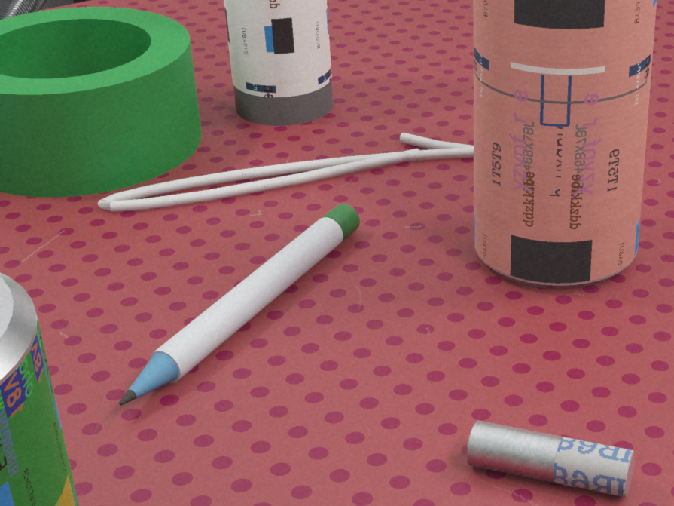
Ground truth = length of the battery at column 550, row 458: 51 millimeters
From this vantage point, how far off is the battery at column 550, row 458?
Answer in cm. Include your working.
Actual size = 5.1 cm (your figure)
Edges: (468, 441), (632, 474)
Apparent size = sqrt((632 - 468)^2 + (474 - 441)^2) = 167 px
Focal length ≈ 1260 px
Depth = focal length * actual size / apparent size = 1260 * 5.1 / 167 = 38.5 cm
